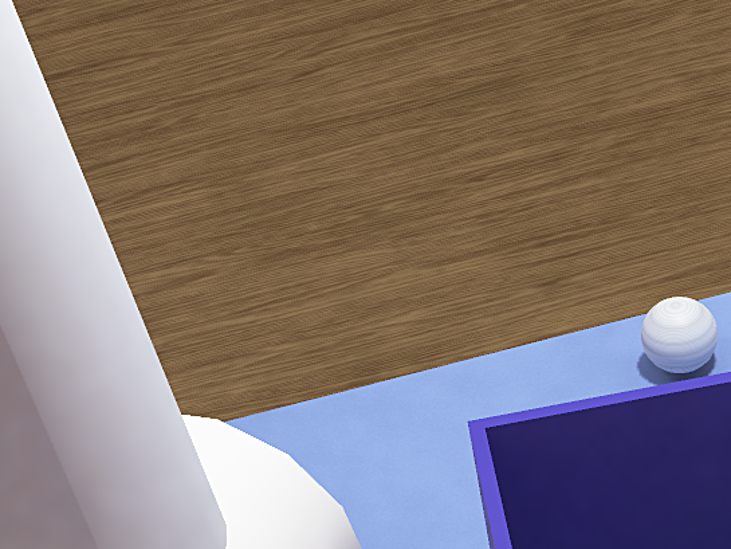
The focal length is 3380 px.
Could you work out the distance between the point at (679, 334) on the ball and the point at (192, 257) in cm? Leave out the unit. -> 174.2
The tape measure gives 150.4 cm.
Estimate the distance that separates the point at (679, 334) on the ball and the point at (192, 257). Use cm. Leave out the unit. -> 150.4
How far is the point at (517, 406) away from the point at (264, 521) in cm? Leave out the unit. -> 21.5
